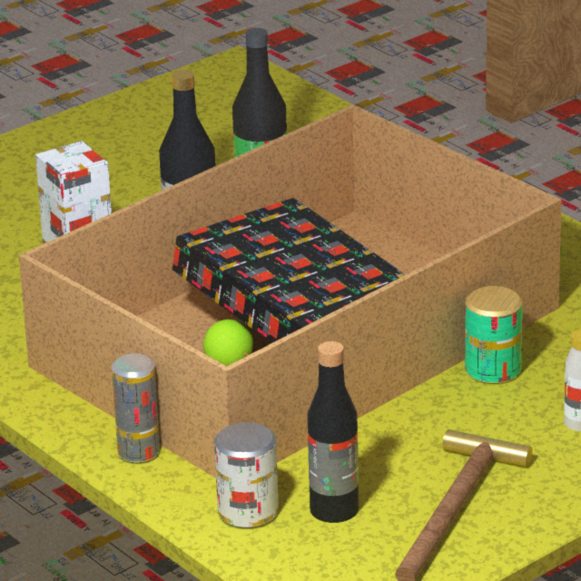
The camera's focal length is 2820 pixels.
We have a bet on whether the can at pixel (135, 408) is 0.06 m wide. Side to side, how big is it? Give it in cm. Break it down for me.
Distance from the camera ≈ 348.7 cm
Opposite edges: (115, 409), (156, 406)
Apparent size = √((156 - 115)² + (409 - 406)²) = 41 px
Physical size = distance from the camera · apparent size / focal length = 348.7 · 41 / 2820 = 5.1 cm
